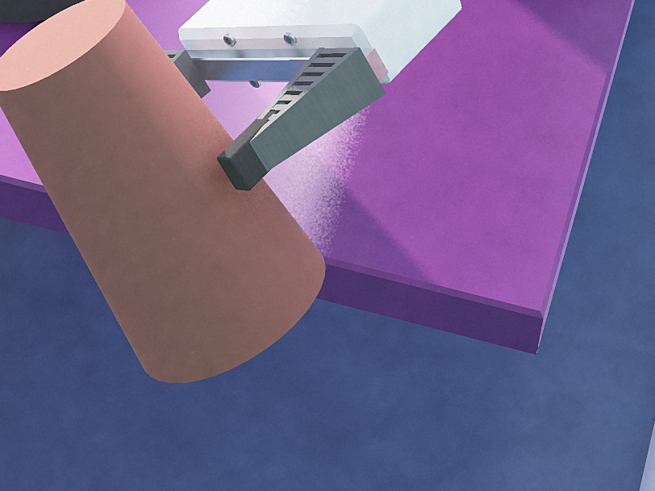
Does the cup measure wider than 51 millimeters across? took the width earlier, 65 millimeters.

Yes

